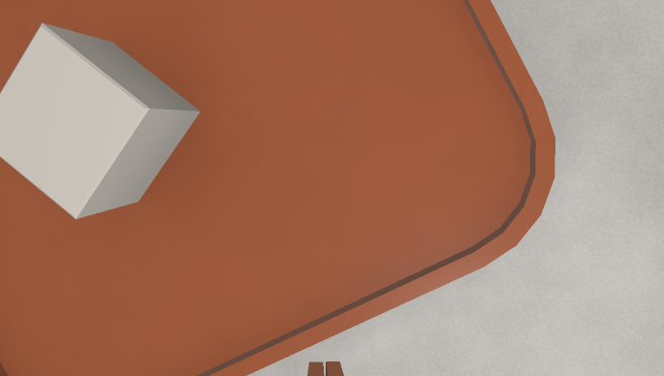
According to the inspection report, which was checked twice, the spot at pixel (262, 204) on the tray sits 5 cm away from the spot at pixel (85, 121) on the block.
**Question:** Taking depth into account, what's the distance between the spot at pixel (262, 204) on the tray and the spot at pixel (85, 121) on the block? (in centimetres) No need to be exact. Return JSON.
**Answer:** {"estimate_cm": 5}

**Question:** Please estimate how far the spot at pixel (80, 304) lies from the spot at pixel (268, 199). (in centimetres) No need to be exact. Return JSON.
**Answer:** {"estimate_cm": 7}

